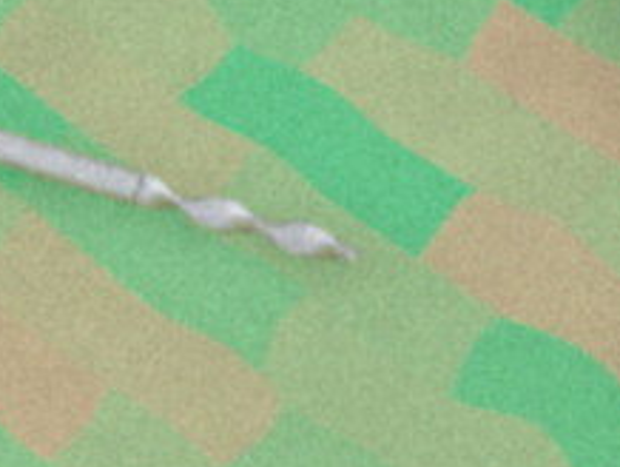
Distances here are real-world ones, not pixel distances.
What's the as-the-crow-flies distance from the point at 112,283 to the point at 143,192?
0.7 inches
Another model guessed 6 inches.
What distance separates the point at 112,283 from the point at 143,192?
0.7 inches
